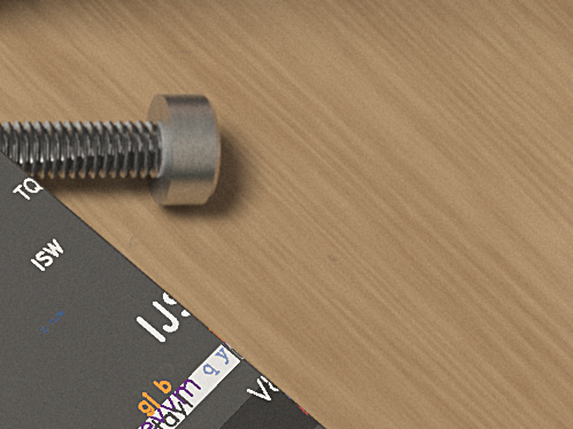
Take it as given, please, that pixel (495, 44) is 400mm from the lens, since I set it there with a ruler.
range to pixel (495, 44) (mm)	400
